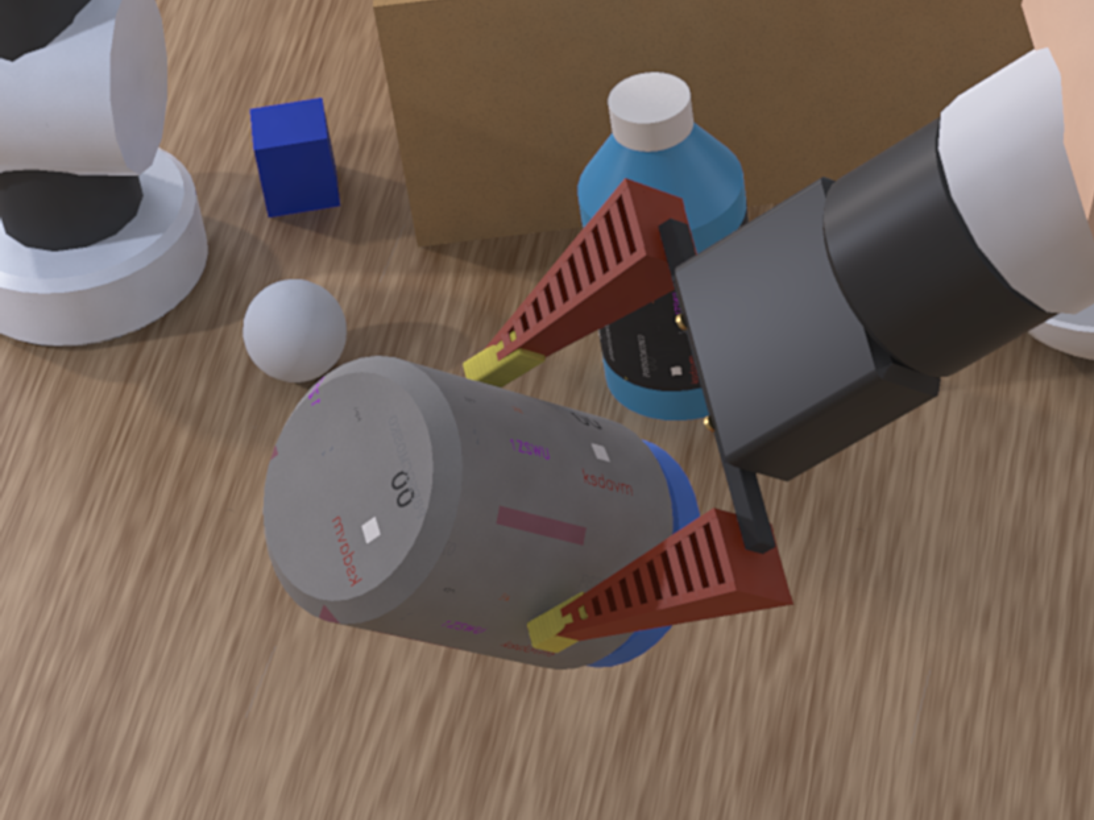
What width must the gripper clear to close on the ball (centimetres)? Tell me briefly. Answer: The ball: about 4 centimeters.
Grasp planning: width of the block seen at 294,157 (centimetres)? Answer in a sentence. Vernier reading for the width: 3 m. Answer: 3 m can't be right. It looks like about 3 centimeters.
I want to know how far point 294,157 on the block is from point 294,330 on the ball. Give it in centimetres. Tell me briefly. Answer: ~11 centimeters
